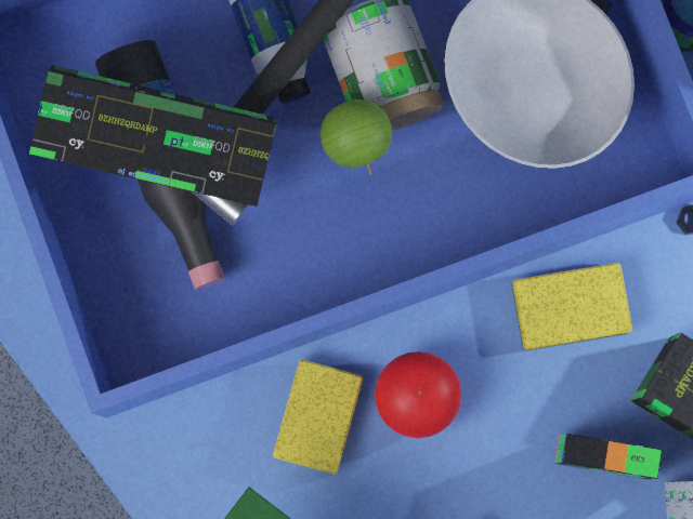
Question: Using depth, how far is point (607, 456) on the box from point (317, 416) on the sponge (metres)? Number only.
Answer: 0.27

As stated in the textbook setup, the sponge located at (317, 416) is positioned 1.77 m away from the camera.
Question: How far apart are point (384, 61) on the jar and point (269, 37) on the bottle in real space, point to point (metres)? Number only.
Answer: 0.11

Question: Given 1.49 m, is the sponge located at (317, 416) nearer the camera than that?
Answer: no

